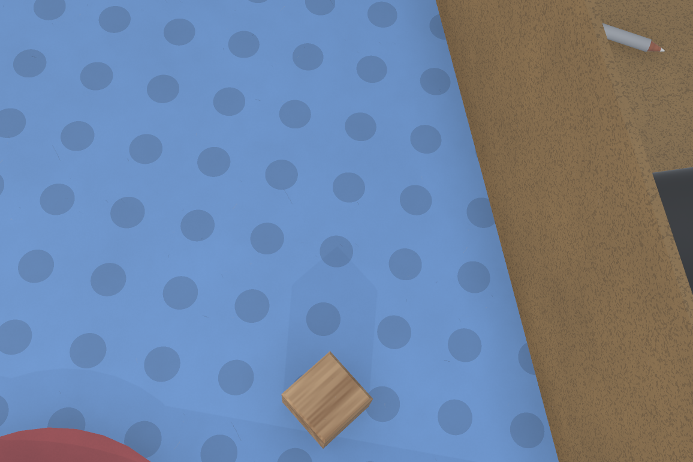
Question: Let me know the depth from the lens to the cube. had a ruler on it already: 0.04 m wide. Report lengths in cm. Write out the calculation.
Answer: Actual span = 4.0 cm, as given
Opposite edges: (300, 422), (352, 376)
Span in pixels = √((352 − 300)² + (422 − 376)²) = 69 px
Focal length ≈ 870 px
Depth = focal length × actual span ÷ span in pixels = 870 × 4.0 ÷ 69 = 50.4 cm
